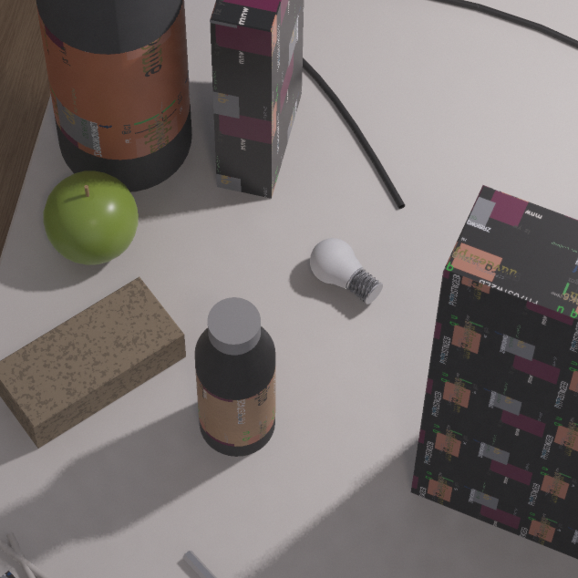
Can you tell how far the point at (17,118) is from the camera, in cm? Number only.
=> 231
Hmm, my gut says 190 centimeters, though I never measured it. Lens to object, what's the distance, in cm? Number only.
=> 231
